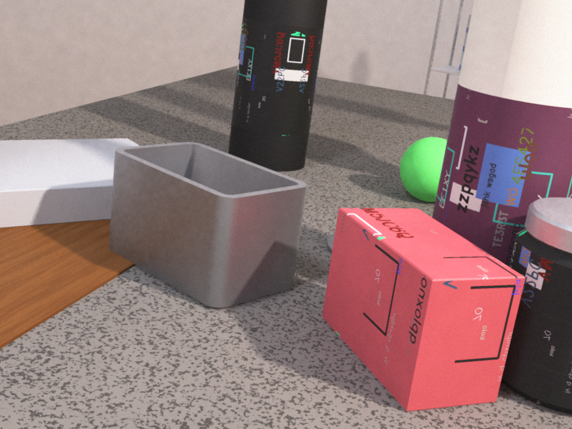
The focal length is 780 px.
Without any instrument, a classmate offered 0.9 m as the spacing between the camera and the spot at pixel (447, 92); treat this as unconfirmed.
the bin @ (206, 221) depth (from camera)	0.48 m
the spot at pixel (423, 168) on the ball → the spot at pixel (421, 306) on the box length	0.4 m
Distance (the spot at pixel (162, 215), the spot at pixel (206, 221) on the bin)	0.04 m
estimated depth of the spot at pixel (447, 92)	4.46 m
